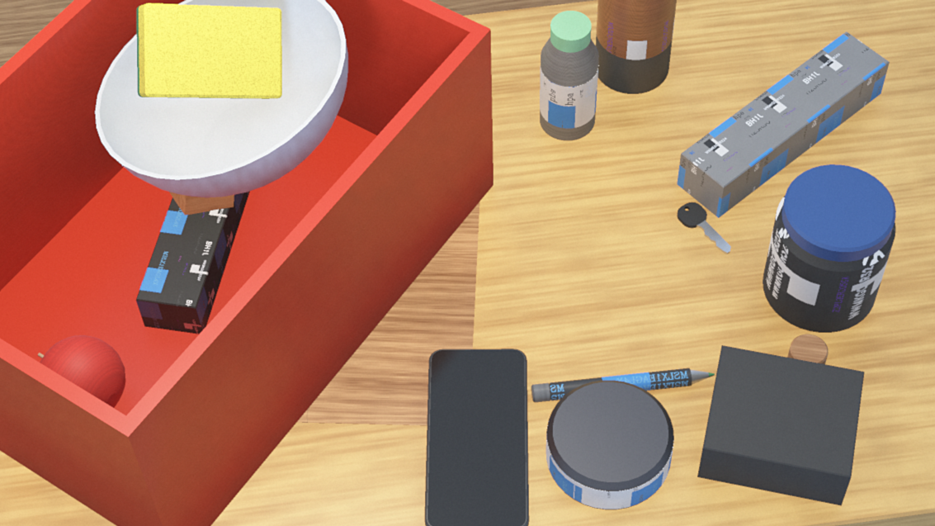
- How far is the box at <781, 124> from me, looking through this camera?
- approx. 1243 millimeters
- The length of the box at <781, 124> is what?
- approx. 189 millimeters
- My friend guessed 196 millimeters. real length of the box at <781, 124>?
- approx. 189 millimeters
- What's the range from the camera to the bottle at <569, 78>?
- approx. 1229 millimeters
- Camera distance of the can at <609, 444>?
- approx. 1094 millimeters
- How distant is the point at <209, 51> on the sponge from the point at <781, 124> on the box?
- approx. 429 millimeters
